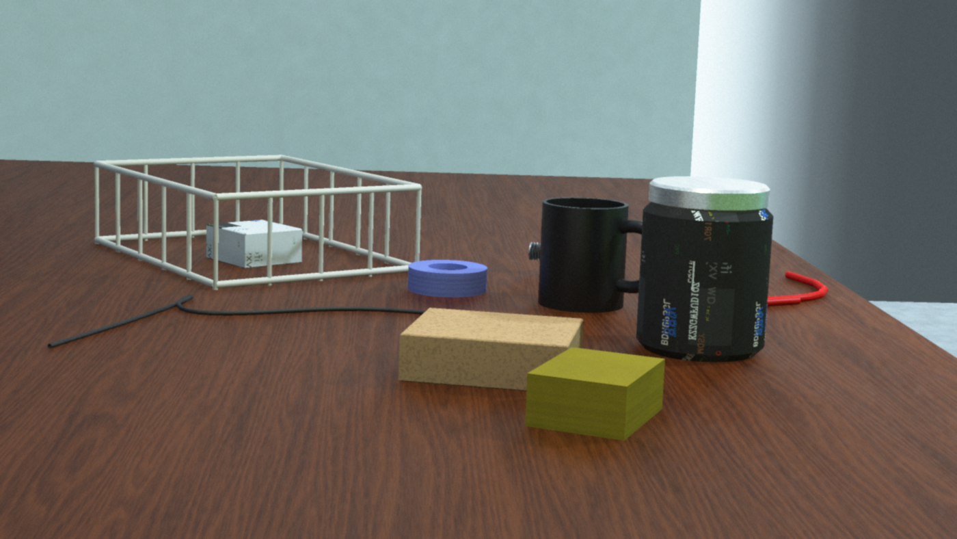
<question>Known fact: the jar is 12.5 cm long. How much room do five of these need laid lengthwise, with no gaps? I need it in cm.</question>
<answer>Going by the figure you gave, it's 62.5 cm.</answer>
